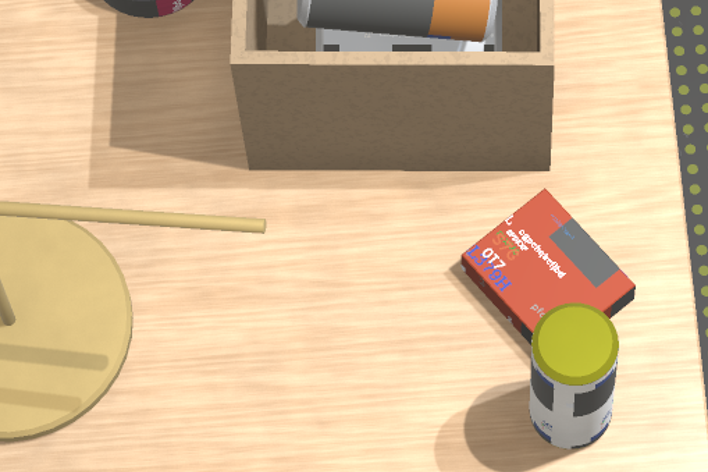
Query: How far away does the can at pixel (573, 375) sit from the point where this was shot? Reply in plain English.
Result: The distance from the camera to the can at pixel (573, 375) is 197 centimetres.
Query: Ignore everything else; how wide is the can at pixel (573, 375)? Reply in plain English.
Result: For the can at pixel (573, 375), the width is 5 centimetres.
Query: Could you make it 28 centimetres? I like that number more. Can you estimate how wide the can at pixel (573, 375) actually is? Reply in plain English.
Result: The width of the can at pixel (573, 375) is 5 centimetres.
